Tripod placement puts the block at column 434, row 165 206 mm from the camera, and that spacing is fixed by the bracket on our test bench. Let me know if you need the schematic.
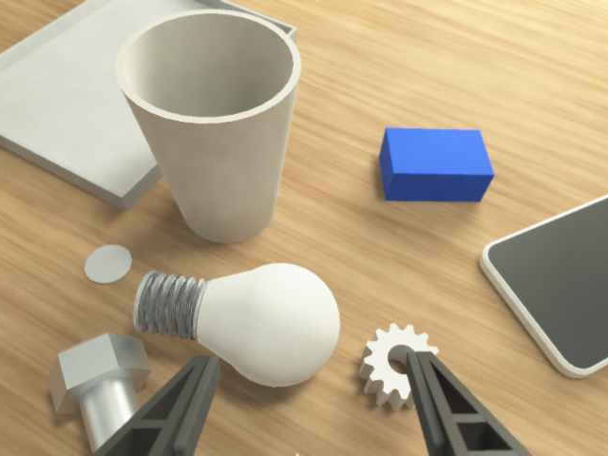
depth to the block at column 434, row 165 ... 206 mm
